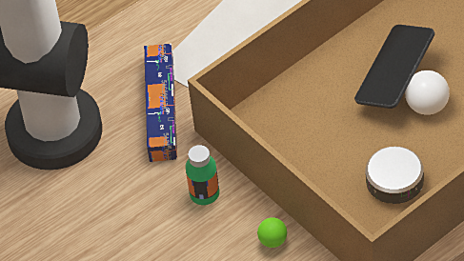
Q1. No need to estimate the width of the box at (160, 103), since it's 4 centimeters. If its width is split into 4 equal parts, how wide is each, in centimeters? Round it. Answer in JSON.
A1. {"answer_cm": 1}

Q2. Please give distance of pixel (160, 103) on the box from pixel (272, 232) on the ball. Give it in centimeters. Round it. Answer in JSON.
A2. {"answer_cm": 28}

